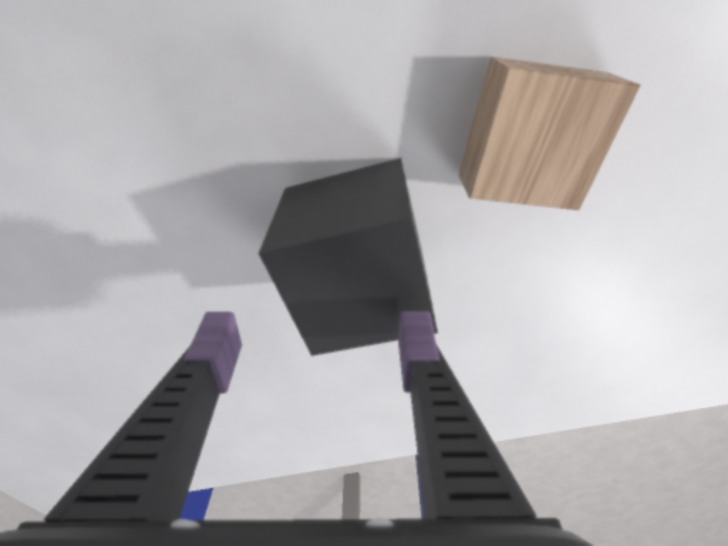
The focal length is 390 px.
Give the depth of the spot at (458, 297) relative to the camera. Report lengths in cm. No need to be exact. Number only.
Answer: 20
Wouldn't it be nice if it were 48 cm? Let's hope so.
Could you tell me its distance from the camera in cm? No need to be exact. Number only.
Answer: 20
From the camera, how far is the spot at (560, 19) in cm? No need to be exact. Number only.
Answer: 13
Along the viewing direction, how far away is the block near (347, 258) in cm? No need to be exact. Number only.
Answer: 12
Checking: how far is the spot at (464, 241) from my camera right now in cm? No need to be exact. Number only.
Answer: 18
